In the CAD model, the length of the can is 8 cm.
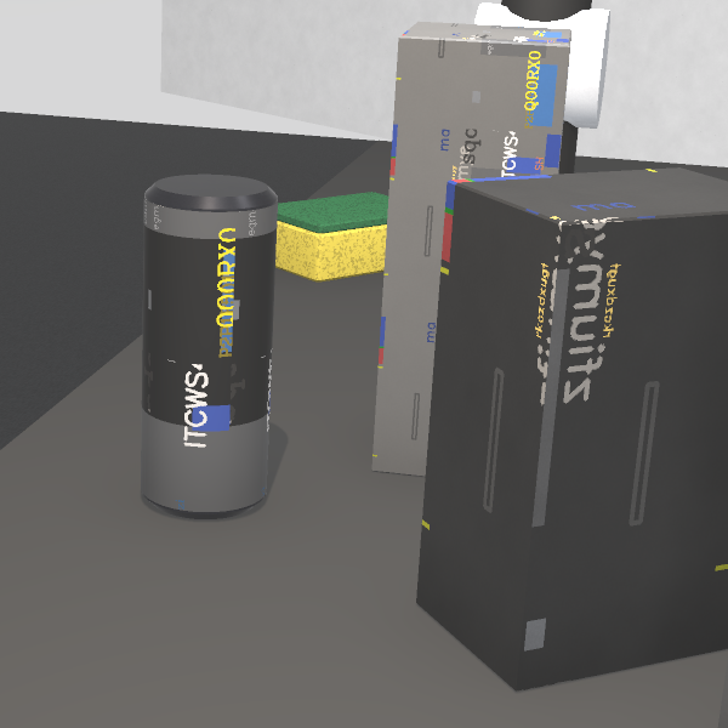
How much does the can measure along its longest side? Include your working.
Physical size = 8.0 cm (given)
There's nothing to calculate: the length is 8.0 cm.
